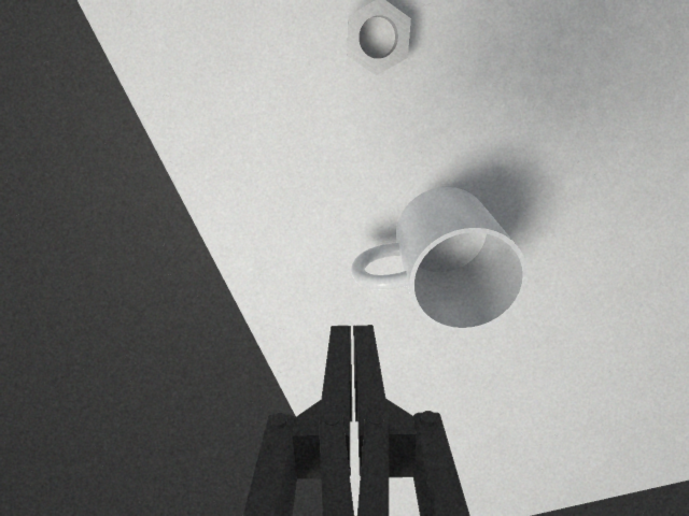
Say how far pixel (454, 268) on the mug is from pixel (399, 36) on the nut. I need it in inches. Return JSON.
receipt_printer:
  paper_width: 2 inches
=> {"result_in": 7}
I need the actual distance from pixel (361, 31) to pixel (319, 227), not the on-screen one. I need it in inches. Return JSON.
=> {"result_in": 6}
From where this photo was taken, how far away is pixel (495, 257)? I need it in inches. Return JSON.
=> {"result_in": 13}
